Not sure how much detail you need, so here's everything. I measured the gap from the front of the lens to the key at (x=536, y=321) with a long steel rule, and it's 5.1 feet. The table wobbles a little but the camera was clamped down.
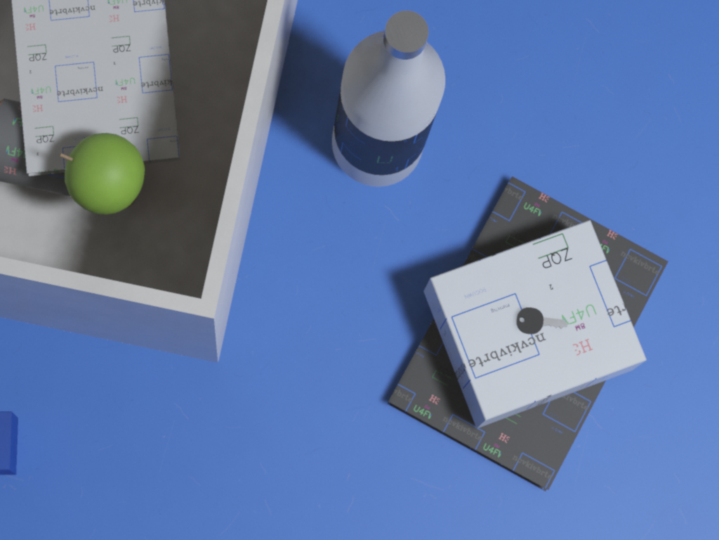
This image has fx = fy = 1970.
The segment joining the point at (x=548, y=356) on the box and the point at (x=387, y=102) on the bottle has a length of 0.8 feet.
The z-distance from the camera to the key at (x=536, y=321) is 5.1 feet.
